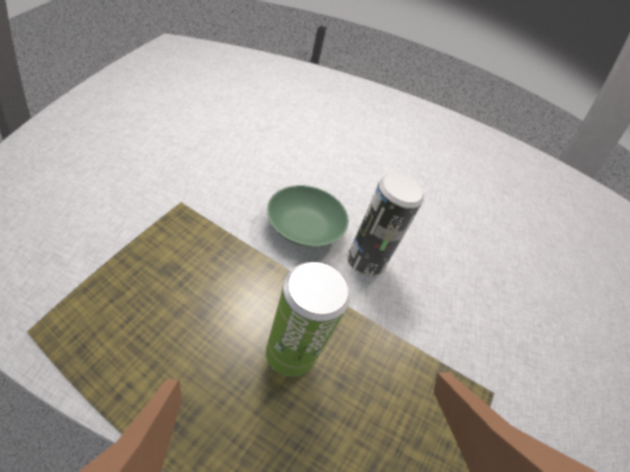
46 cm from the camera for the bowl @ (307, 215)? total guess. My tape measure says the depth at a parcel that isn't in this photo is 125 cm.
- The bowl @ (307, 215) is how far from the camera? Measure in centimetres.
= 51.5
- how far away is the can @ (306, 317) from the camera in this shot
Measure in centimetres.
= 26.4
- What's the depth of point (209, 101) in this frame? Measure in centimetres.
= 67.5
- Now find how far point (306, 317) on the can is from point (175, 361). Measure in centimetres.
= 17
